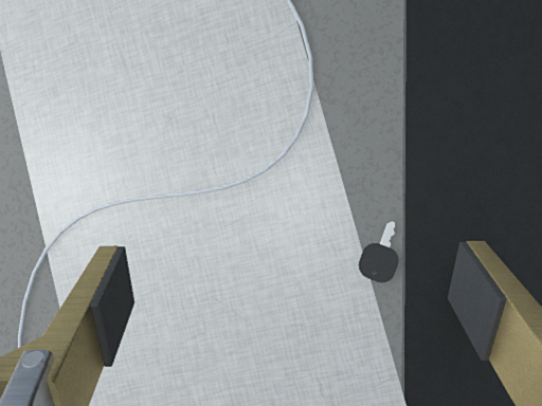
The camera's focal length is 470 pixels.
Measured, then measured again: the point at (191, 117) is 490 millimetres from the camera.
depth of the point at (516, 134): 1456 millimetres
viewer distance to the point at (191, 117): 490 millimetres
